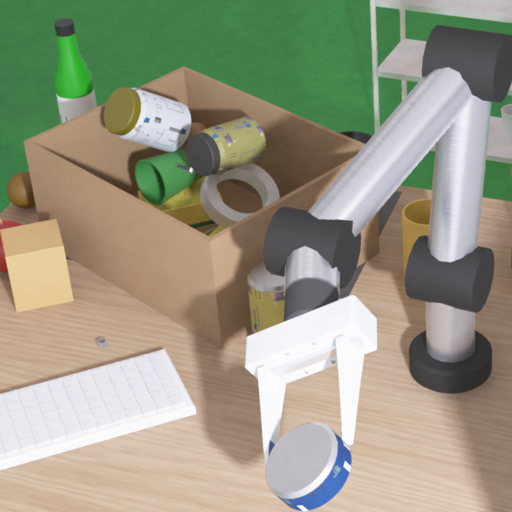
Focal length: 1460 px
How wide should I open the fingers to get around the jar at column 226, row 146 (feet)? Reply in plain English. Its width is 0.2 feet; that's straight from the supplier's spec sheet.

0.2 feet wide.

